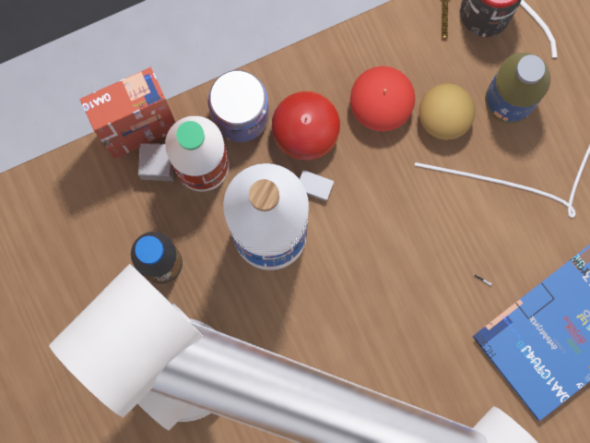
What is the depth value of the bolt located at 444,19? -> about 1.69 m
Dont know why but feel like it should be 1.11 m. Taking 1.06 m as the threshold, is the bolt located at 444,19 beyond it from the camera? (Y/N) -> Y
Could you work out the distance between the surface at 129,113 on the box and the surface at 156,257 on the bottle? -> about 0.16 m
